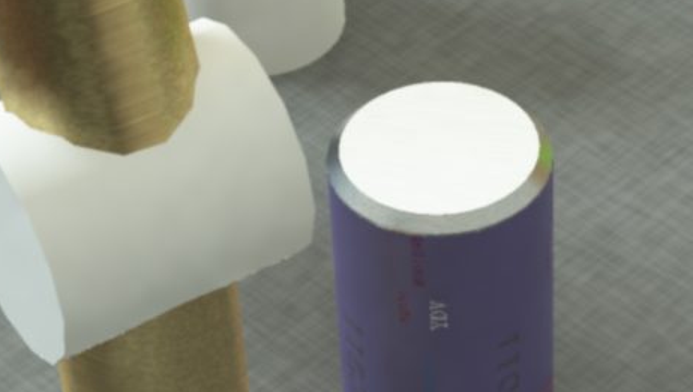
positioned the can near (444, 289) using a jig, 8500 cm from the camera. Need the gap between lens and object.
About 78.2 cm, going by the photo. Is 8500 cm a typo?
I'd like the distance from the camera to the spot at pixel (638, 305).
I'd say 90.9 cm.
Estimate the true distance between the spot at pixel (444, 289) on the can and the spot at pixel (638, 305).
Roughly 14.6 cm.
